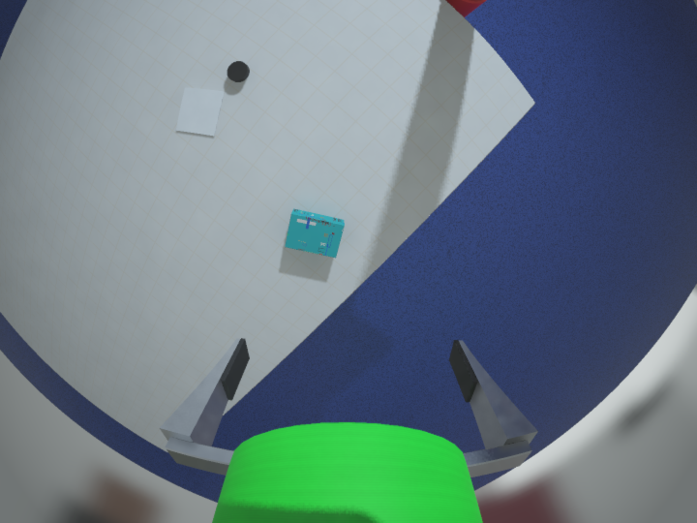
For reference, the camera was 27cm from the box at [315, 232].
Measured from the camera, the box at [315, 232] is 27cm away.
